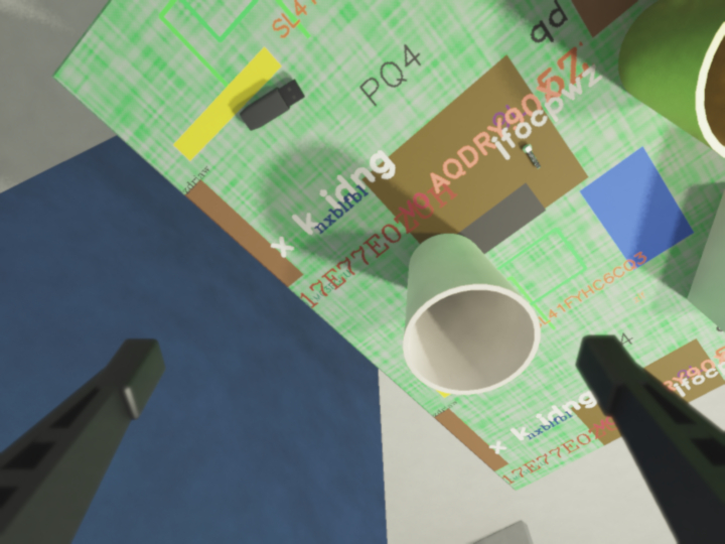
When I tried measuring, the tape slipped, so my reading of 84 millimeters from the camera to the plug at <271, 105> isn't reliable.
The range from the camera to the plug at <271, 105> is 287 millimeters.
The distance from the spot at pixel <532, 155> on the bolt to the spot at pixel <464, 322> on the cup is 123 millimeters.
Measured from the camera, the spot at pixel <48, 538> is 66 millimeters away.
